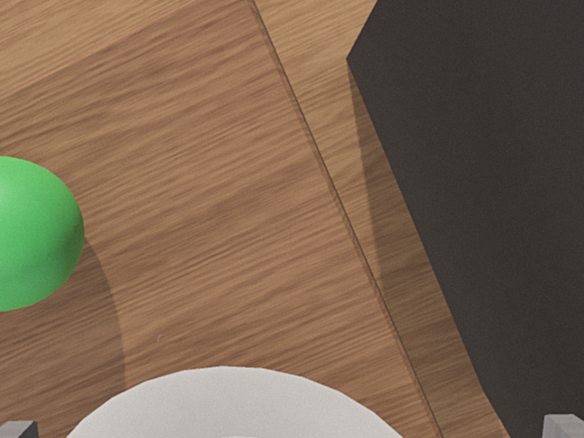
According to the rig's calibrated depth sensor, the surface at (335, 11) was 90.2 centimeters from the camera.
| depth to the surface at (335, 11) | 90.2 centimeters |
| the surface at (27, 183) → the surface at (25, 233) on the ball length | 1.5 centimeters |
